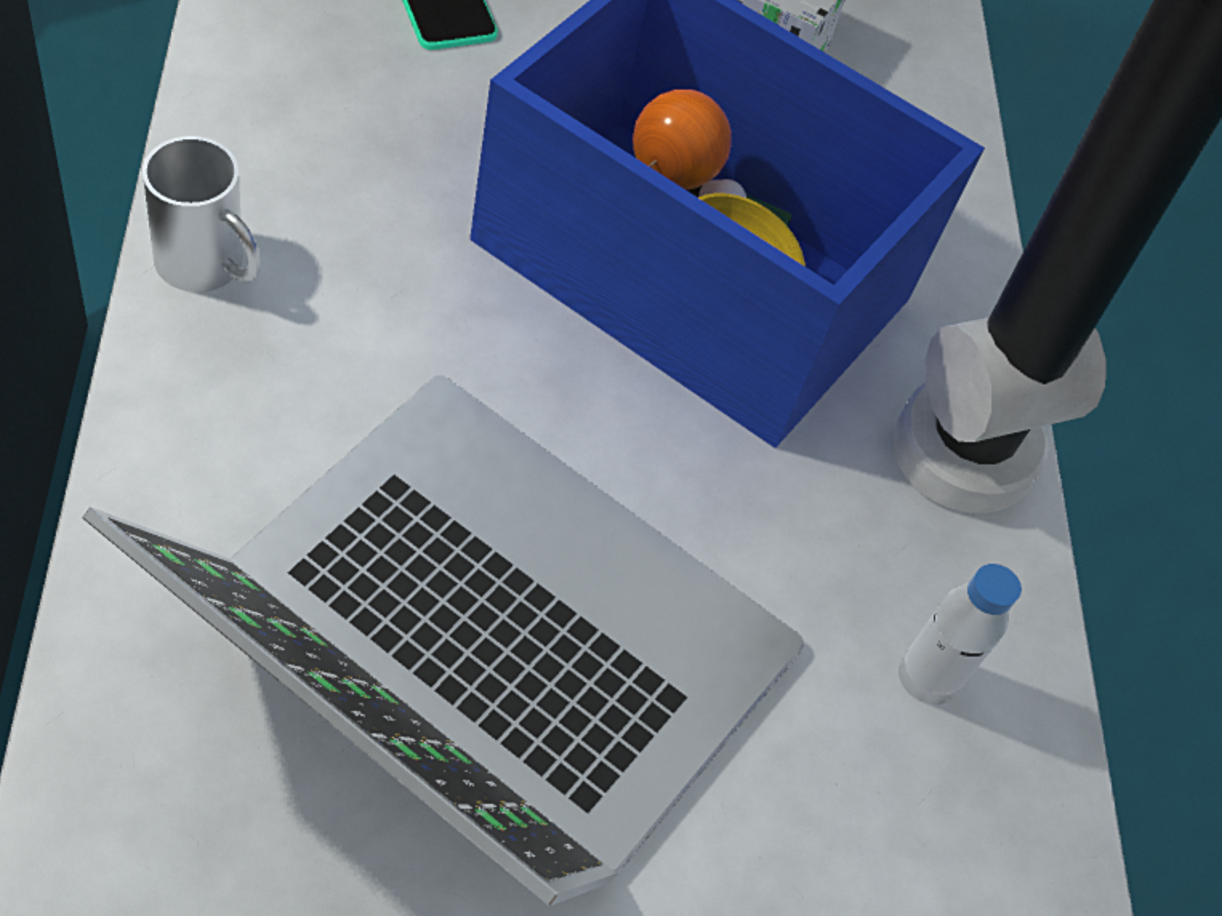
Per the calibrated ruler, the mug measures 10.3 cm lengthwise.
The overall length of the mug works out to 10.3 cm.
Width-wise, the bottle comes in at 3.8 cm.
